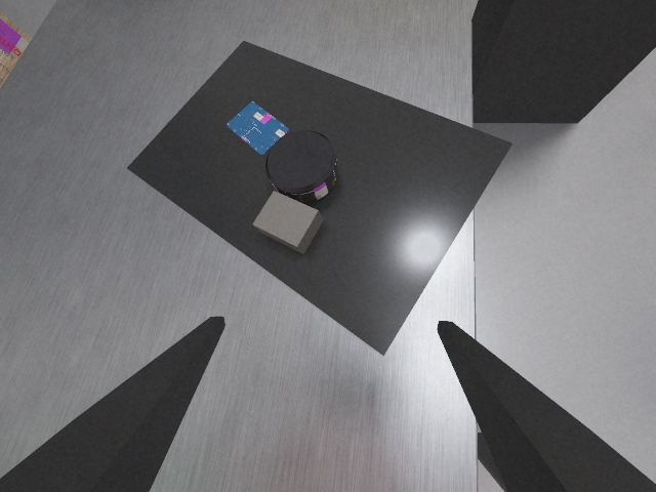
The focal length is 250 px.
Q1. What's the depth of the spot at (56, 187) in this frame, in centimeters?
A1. 39.7 centimetres

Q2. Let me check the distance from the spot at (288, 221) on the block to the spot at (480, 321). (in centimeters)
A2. 107.9 centimetres

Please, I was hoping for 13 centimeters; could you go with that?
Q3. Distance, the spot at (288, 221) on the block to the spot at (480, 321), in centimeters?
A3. 107.9 centimetres

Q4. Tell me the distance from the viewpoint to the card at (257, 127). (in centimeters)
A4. 36.3 centimetres

